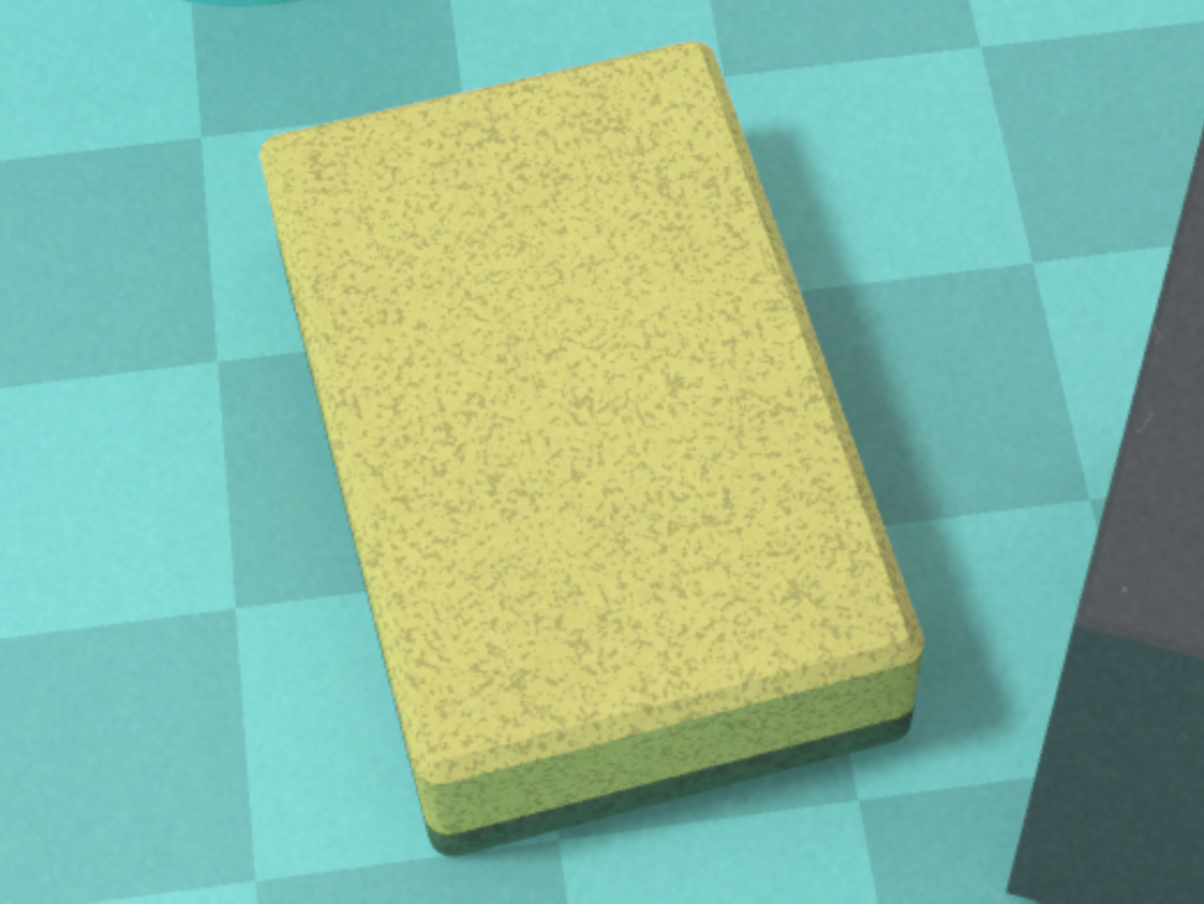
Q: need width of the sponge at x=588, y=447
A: About 60 millimeters.
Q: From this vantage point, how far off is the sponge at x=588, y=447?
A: Estimated at 358 millimeters.
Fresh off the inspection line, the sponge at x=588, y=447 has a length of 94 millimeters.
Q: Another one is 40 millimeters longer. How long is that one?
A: That would be 134 millimeters.
